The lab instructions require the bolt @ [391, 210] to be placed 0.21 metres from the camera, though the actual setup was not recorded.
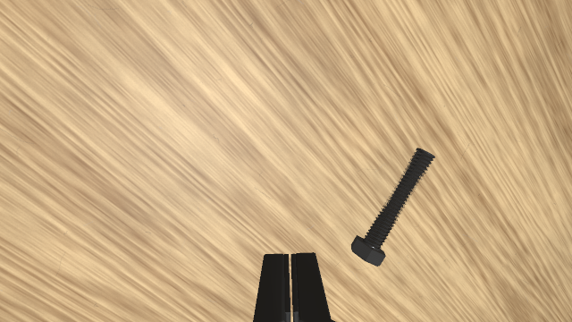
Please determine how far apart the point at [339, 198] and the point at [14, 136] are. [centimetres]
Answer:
Close to 21.6 cm.
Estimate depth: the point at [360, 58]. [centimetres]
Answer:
The point at [360, 58] sits about 25.7 cm away.
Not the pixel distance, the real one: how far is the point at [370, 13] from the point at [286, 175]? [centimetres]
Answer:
About 12.8 cm, straight-line.
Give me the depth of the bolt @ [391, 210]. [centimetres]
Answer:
Looks like 27.7 cm.
